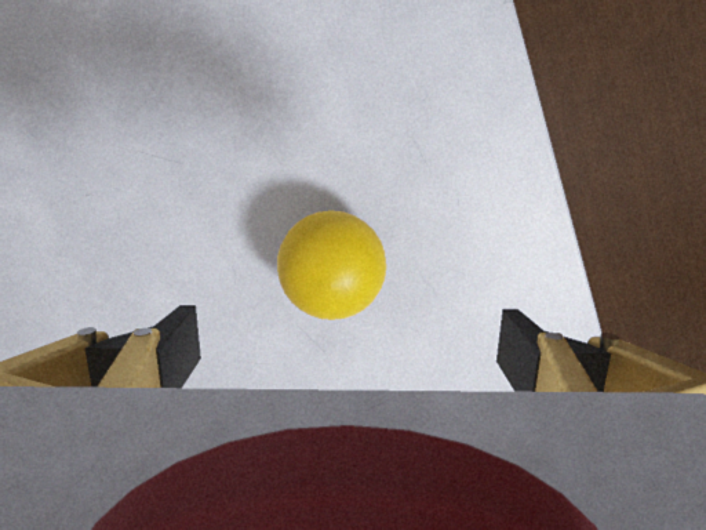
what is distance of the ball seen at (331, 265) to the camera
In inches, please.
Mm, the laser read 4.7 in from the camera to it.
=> 4.7 in
